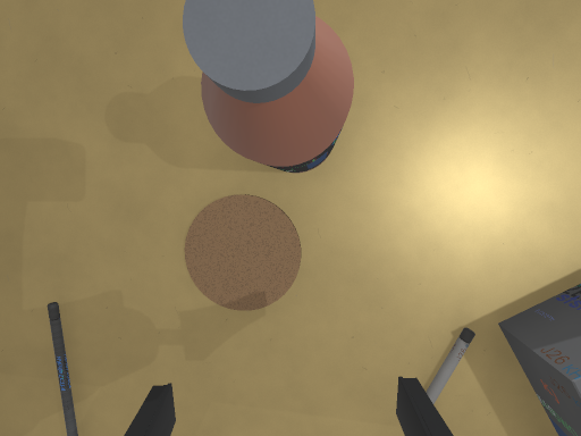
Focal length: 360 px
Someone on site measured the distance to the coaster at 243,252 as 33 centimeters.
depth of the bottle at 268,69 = 10 centimeters
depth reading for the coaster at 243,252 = 33 centimeters
